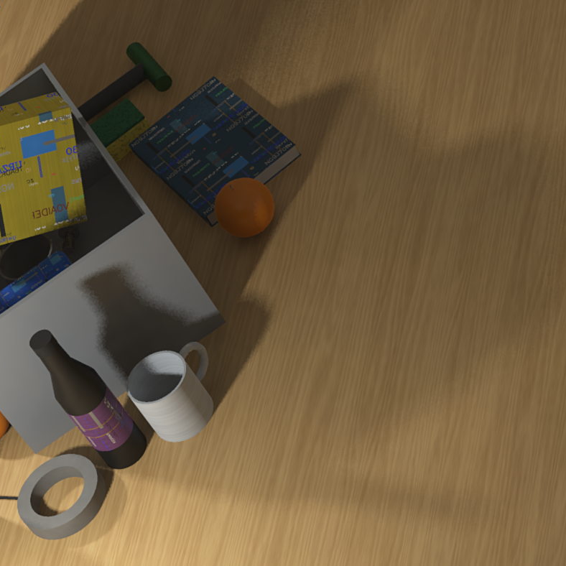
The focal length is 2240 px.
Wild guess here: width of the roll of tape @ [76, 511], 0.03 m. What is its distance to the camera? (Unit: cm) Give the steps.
True size ≈ 11.1 cm
Edge pixels: (27, 525), (95, 468)
Size in the image = sqrt((95 - 27)^2 + (525 - 468)^2) = 89 px
Distance = focal length * true size / size in the image = 2240 * 11.1 / 89 = 279.4 cm
